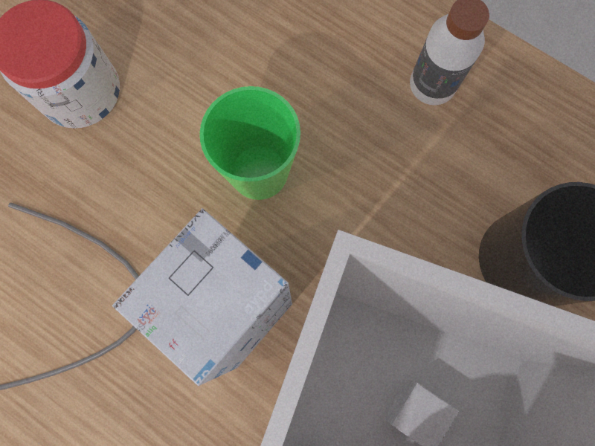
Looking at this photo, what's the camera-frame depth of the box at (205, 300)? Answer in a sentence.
It's about 30.8 centimeters away.
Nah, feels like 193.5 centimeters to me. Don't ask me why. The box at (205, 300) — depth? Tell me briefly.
Depth: 30.8 centimeters.
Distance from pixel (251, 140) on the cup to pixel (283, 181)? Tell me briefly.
Estimated: 5.8 centimeters.
